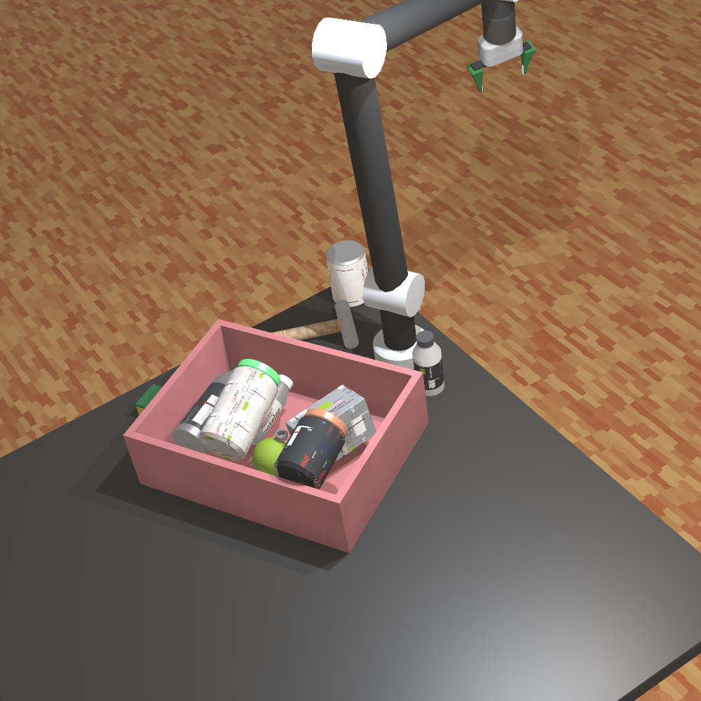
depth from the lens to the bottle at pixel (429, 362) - 217 cm
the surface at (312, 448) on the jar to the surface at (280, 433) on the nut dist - 17 cm
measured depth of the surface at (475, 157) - 413 cm
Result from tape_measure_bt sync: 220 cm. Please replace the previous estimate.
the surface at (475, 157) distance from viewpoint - 220 cm
